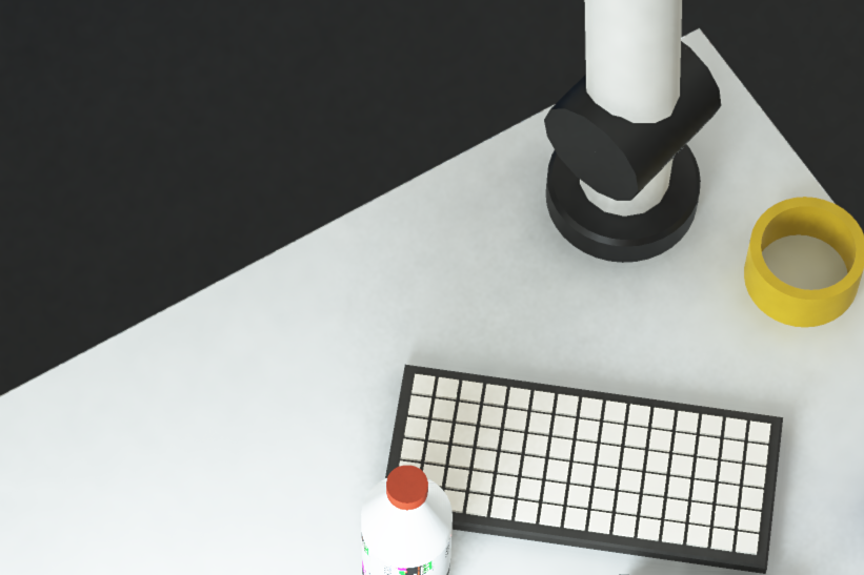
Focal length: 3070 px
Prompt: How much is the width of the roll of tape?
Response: 0.09m

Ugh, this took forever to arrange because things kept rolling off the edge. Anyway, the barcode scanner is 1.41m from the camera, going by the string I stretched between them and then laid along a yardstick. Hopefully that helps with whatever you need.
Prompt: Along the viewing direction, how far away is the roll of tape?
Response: 2.49m

